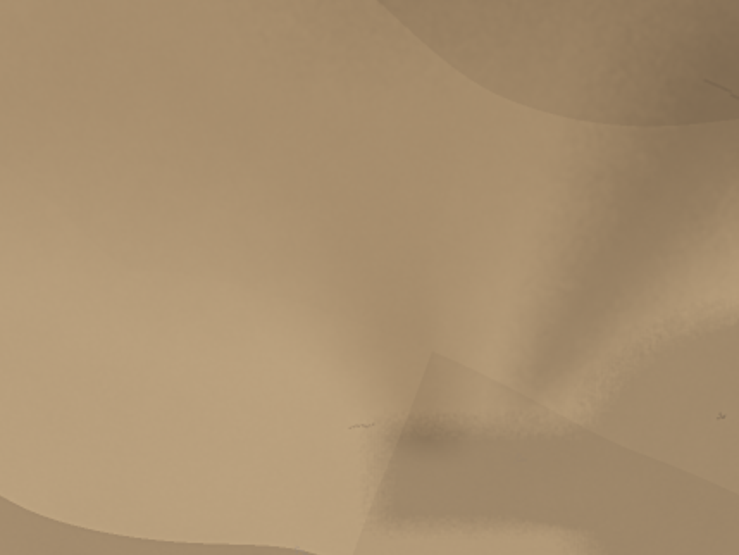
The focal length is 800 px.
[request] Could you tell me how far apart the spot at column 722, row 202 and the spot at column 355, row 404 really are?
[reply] 5.9 cm
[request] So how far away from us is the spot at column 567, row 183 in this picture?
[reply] 10.6 cm
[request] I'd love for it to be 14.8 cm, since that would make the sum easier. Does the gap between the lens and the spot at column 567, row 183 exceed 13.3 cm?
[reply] nope
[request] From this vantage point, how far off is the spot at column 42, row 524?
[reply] 12.8 cm
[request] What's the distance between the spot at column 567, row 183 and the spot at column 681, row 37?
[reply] 2.3 cm
